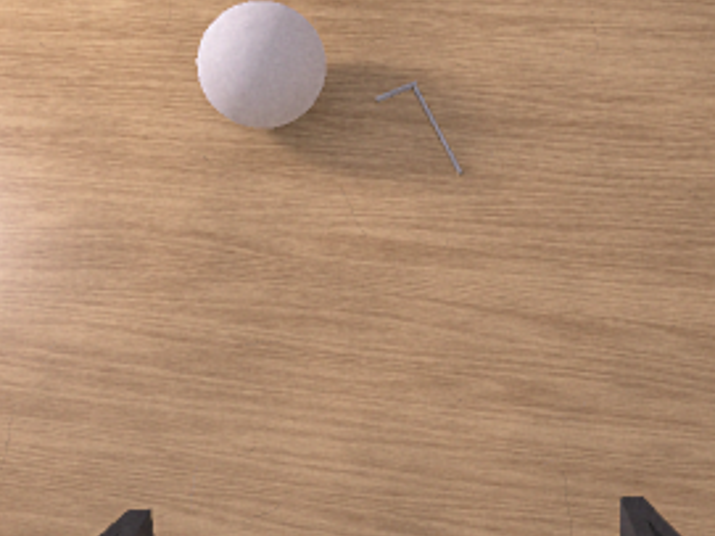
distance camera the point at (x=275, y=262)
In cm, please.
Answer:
38.3
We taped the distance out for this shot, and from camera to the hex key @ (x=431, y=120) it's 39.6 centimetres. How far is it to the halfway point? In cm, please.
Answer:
19.8
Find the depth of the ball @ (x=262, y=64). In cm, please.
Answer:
36.5
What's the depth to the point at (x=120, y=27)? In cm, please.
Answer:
45.4
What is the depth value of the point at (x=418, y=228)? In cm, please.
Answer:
37.8
